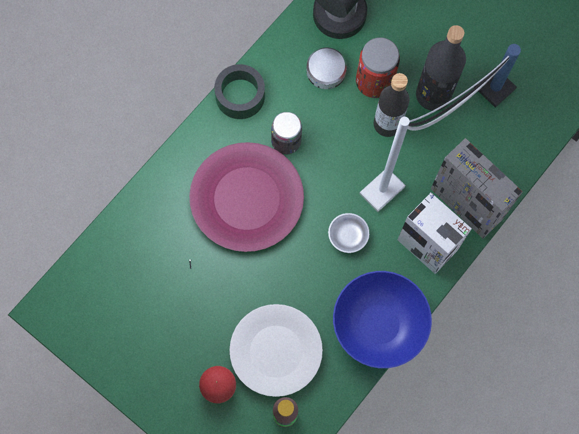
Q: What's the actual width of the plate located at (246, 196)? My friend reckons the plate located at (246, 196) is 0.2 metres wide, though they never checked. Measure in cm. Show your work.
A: Distance: about 225.2 cm
Opposite edges: (189, 196), (303, 196)
Span in the image = 303 - 189 = 114 px
Focal length: about 1100 px
True span = distance * span in the image / focal length = 225.2 * 114 / 1100 = 23.3 cm
